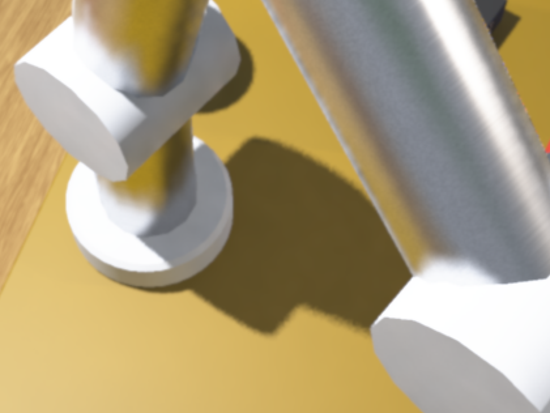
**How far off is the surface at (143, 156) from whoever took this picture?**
approximately 64.1 cm

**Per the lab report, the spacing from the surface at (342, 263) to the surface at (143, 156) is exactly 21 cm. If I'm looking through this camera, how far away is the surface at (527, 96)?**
approximately 81.9 cm

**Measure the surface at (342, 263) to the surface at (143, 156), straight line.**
21 cm

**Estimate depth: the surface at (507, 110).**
approximately 38 cm

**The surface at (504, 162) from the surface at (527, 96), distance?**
approximately 45.8 cm

